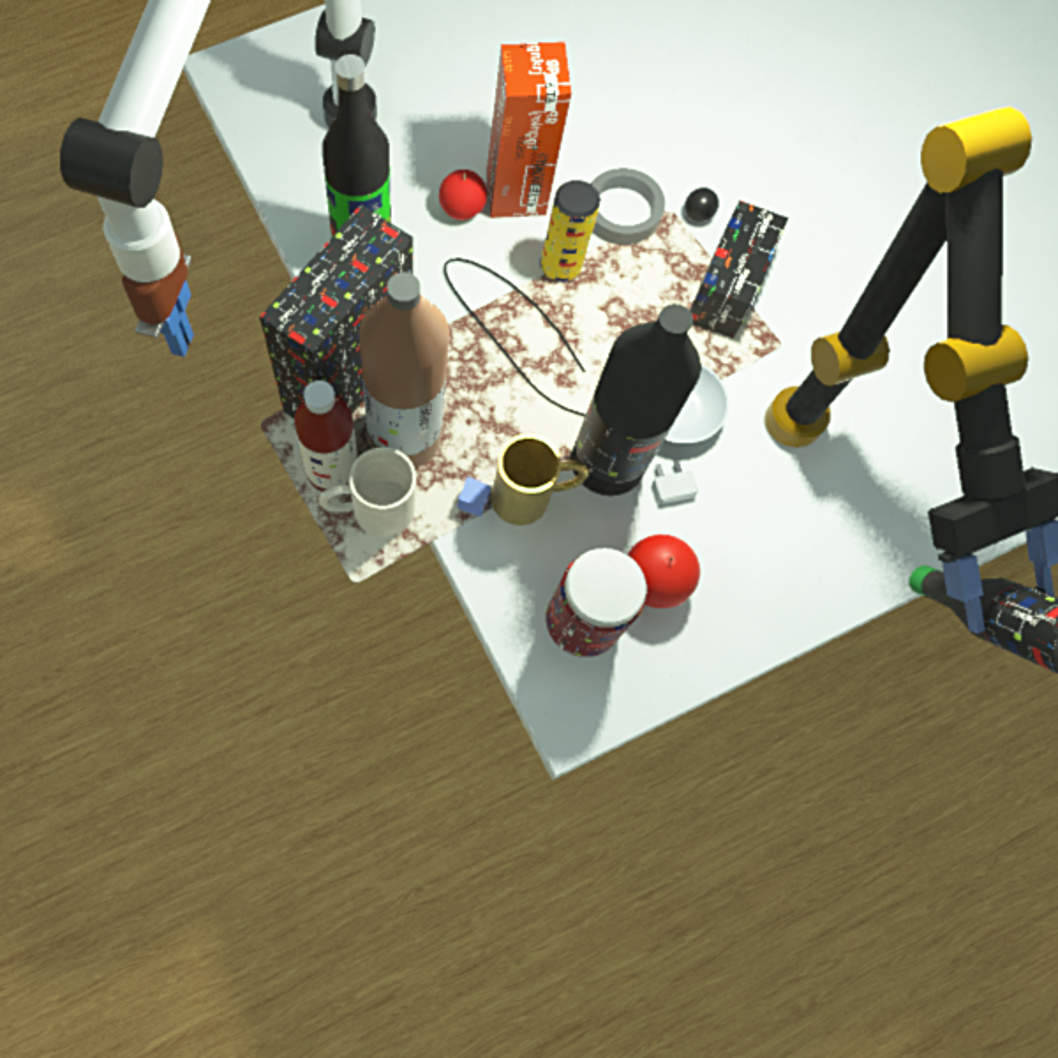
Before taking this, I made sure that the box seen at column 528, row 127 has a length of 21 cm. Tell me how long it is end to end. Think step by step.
Actual size: about 21.0 cm (your figure)
So the length is 21.0 cm.
